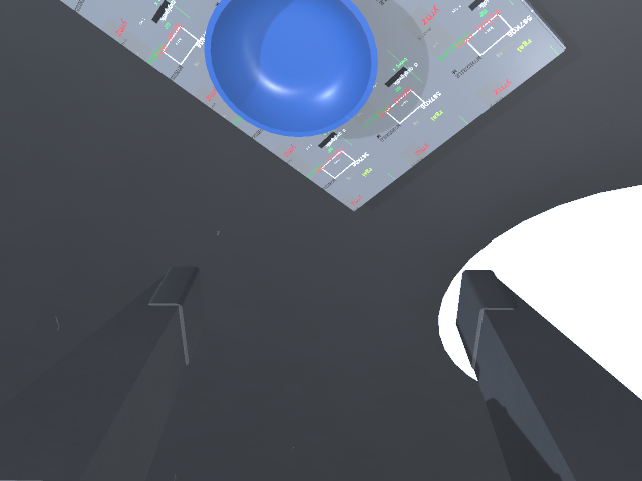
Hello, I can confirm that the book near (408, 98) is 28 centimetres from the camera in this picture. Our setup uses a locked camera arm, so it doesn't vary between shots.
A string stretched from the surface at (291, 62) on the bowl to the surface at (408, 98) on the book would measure 6.3 centimetres.
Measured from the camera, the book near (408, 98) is 28 centimetres away.
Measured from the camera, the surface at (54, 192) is 36.6 centimetres away.
